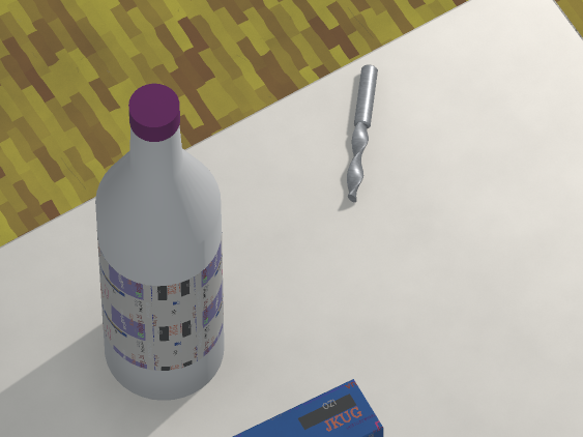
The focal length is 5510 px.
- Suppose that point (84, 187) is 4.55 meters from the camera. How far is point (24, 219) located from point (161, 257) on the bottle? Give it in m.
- 1.14m.
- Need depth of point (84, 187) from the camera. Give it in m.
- 4.55m.
